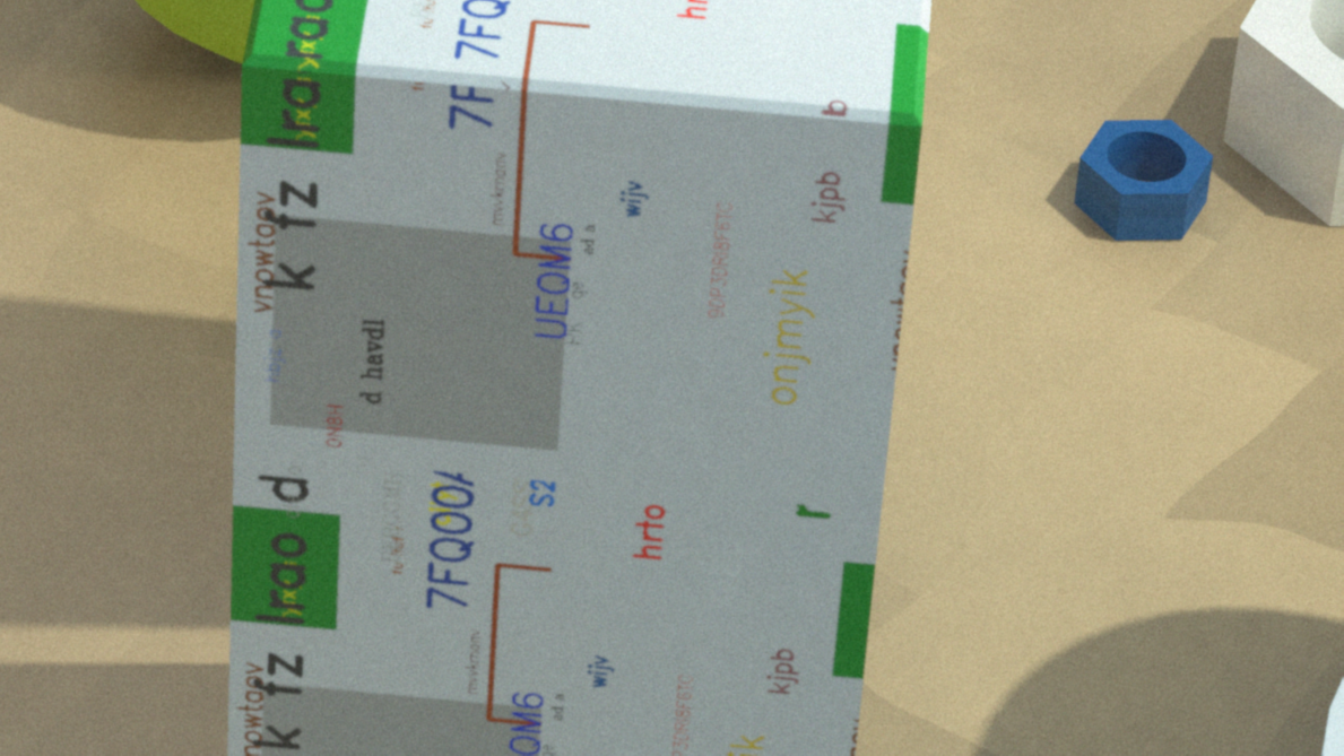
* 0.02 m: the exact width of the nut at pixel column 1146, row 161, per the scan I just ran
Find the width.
0.02 m.
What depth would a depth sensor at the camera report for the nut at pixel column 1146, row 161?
1.019 m.
